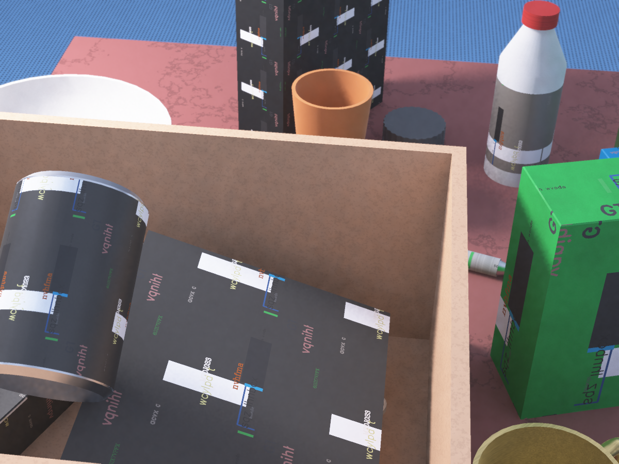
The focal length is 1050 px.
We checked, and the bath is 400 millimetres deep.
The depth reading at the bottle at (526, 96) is 897 millimetres.
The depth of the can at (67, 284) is 530 millimetres.
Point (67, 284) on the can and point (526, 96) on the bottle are 500 millimetres apart.
